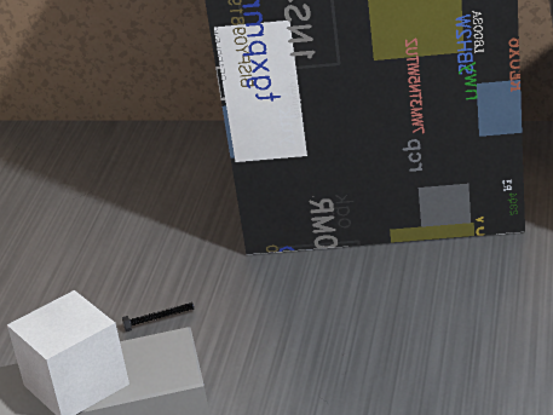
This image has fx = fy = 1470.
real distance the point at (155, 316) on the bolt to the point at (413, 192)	101 mm
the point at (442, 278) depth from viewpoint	511 mm
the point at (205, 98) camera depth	621 mm
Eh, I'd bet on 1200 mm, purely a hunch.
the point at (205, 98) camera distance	621 mm
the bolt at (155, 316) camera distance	508 mm
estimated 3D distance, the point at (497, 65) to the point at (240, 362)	131 mm
